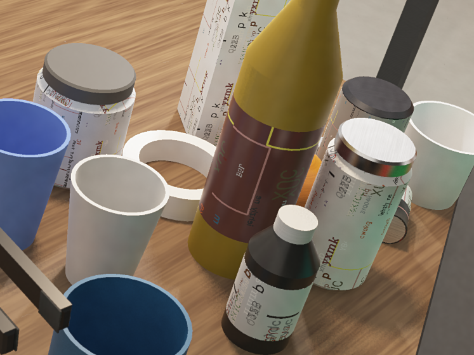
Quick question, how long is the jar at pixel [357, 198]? 14.6 cm
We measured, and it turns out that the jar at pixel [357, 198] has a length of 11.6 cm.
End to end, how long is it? 11.6 cm
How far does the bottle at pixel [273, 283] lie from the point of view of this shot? 63 cm
